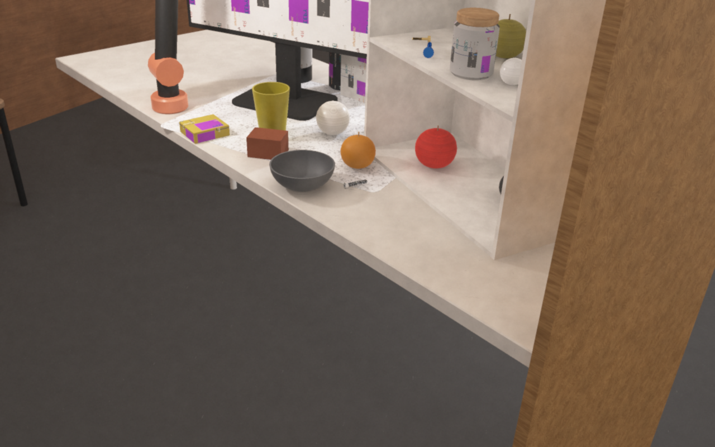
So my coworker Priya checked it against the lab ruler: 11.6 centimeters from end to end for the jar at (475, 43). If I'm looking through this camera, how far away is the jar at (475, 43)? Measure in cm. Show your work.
True span = 11.6 cm (given)
Edges: (469, 79), (479, 7)
Span in the image = √((479 - 469)² + (79 - 7)²) = 73 px
Focal length ≈ 690 px
Distance from the camera = focal length × true span / span in the image = 690 × 11.6 / 73 = 109.6 cm
